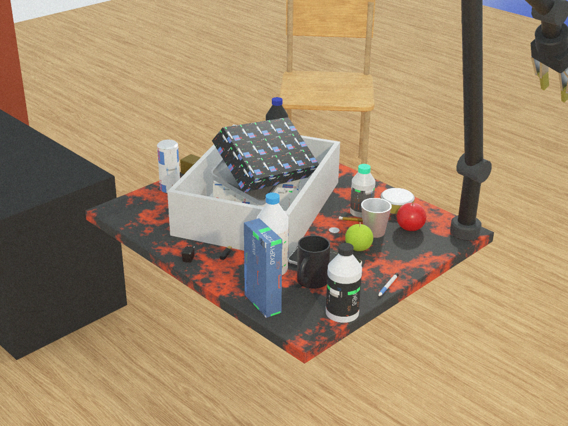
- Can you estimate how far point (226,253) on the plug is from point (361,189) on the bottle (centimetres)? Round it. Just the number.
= 38
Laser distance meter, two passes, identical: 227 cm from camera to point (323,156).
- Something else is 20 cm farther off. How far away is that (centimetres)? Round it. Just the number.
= 247
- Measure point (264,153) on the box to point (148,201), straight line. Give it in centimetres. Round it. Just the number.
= 35
